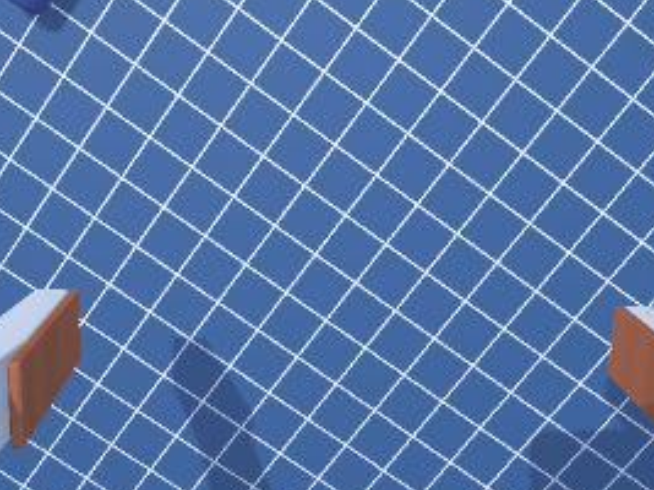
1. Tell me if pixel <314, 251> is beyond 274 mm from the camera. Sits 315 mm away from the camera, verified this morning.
yes
